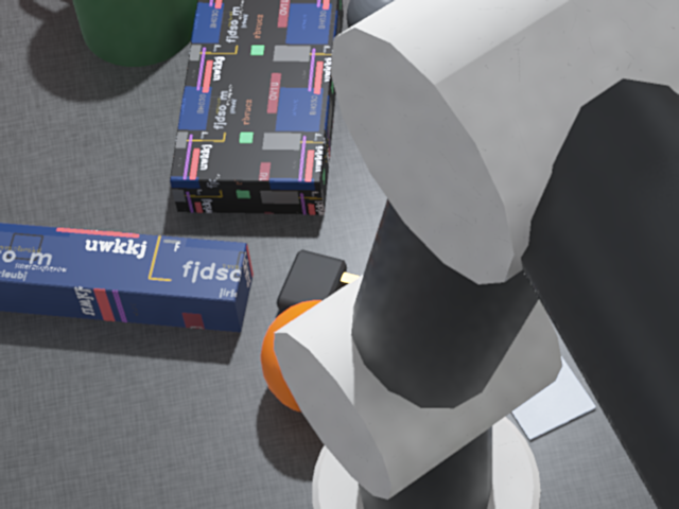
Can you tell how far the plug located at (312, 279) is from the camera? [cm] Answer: 114.8 centimeters
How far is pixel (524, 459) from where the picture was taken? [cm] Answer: 104 centimeters
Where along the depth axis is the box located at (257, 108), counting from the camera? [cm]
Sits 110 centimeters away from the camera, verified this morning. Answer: 110 centimeters
